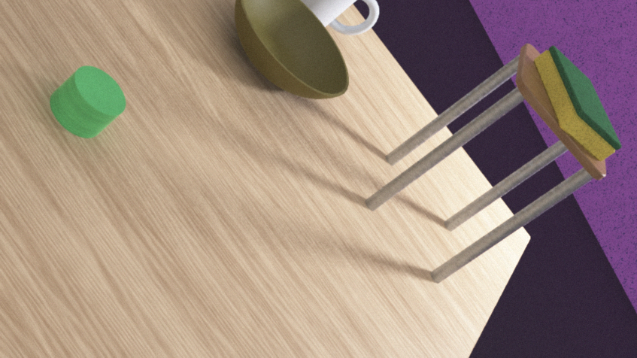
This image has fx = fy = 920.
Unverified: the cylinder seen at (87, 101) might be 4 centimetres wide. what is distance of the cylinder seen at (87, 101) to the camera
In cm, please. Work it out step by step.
Physical span ≈ 4.4 cm
Edge pixels: (62, 126), (112, 79)
Apparent span = √((112 - 62)² + (126 - 79)²) = 69 px
Distance = focal length × physical span / apparent span = 920 × 4.4 / 69 = 58.7 cm
